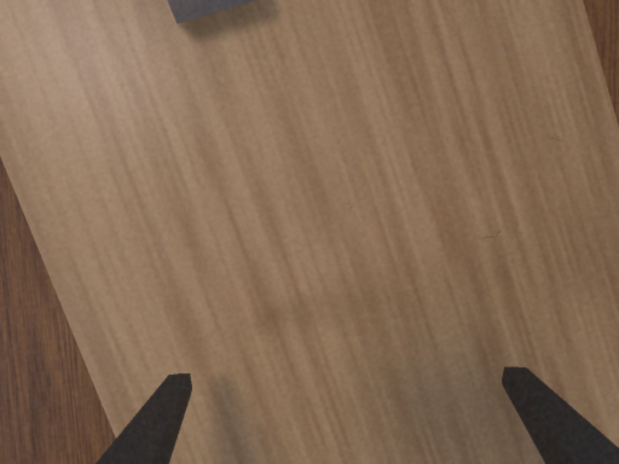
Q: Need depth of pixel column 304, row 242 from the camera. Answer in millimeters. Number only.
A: 151
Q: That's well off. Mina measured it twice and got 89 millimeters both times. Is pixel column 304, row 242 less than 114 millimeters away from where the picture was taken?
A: yes
